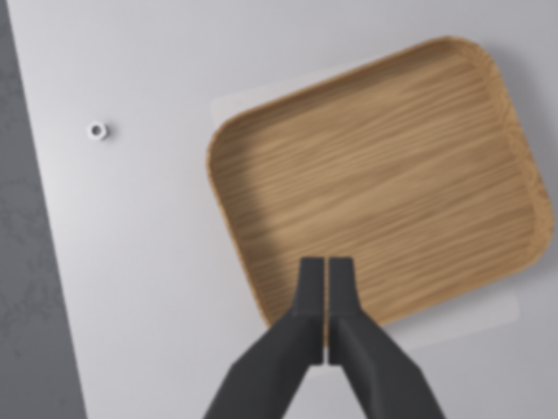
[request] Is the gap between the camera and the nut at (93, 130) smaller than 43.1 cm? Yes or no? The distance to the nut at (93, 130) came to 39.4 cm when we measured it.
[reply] Yes.
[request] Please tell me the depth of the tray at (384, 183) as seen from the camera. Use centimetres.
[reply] Around 37.3 cm.
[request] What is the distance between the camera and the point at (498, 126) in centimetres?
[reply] Around 36.4 cm.
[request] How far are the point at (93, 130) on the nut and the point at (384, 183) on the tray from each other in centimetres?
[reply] Around 24.8 cm.
